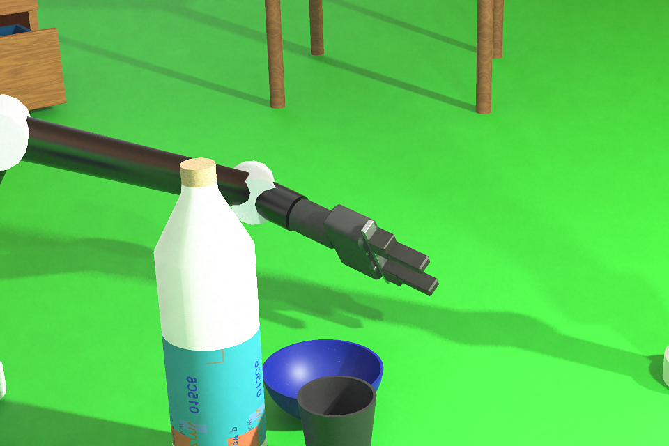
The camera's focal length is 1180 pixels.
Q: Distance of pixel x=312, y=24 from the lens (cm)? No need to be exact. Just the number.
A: 251
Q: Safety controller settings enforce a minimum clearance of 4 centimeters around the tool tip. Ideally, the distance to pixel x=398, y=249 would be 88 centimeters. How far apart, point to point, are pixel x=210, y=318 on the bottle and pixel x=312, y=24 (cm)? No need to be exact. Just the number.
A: 158
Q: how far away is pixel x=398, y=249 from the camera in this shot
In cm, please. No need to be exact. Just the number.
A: 129
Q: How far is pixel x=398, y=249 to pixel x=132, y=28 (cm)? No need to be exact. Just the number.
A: 168
